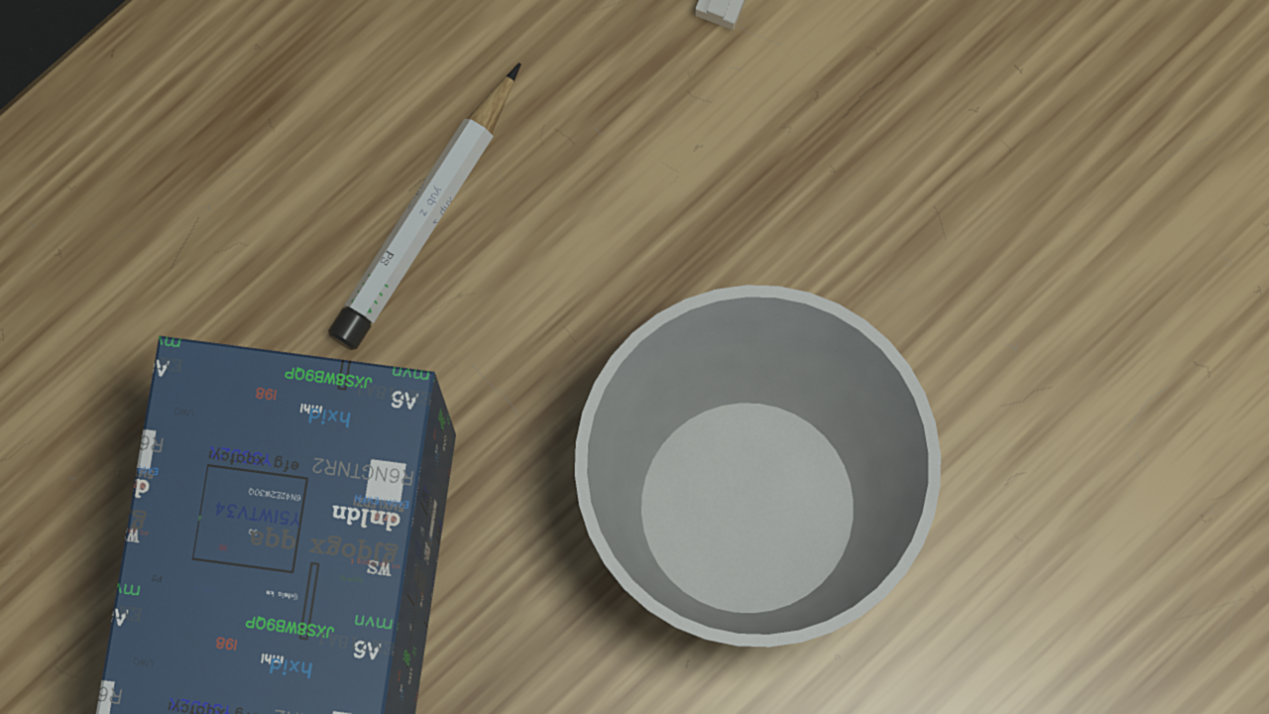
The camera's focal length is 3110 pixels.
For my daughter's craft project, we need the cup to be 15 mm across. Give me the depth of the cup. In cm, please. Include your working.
Physical span ≈ 9.0 cm
Edges: (575, 466), (940, 466)
Span in pixels = 940 - 575 = 365 px
Depth = focal length · physical span / span in pixels = 3110 · 9.0 / 365 = 76.7 cm
